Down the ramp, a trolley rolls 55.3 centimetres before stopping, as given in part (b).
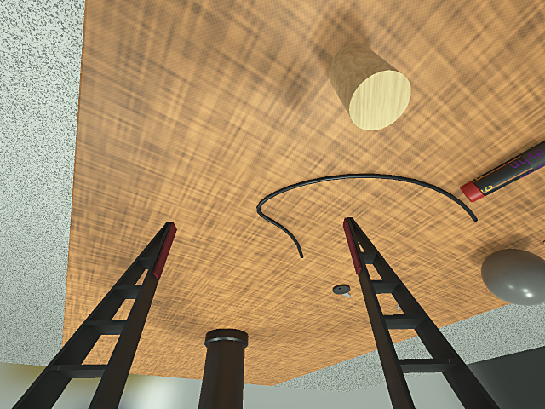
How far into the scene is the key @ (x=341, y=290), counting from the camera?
37.7 centimetres
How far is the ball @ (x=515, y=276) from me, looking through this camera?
27.6 centimetres
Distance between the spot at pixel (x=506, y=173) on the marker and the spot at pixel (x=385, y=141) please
11.2 centimetres
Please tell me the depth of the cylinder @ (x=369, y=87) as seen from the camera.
11.8 centimetres
